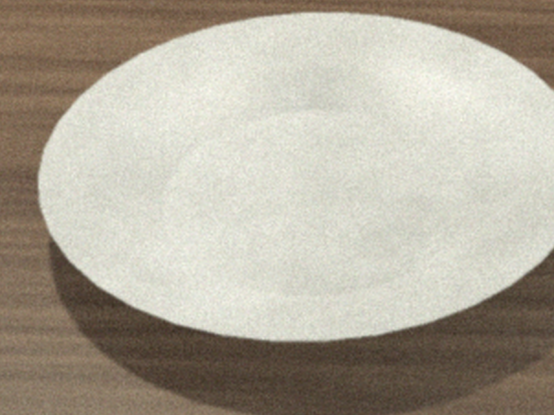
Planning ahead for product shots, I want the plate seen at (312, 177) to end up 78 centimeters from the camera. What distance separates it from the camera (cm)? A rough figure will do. 69 centimeters
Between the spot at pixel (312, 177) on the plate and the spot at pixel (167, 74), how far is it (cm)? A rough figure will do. 6 centimeters
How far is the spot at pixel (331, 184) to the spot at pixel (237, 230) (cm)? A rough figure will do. 3 centimeters
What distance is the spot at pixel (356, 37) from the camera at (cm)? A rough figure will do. 73 centimeters
